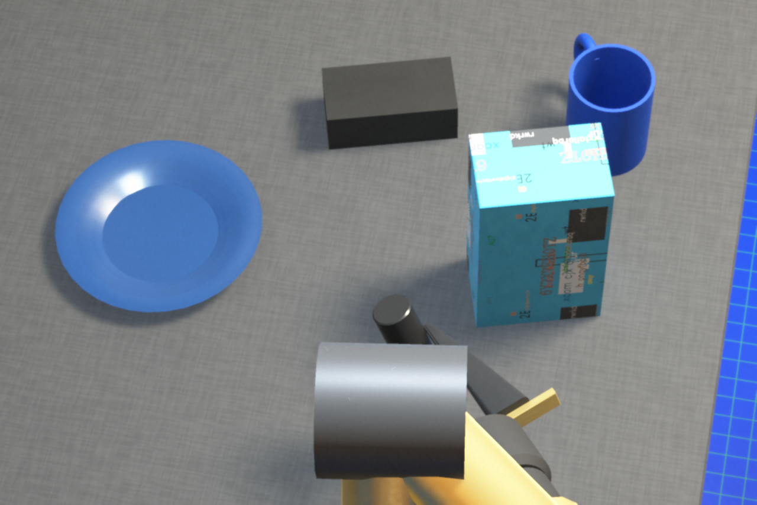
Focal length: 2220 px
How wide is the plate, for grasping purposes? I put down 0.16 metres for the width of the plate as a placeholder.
~0.17 metres
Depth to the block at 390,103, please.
~1.81 metres
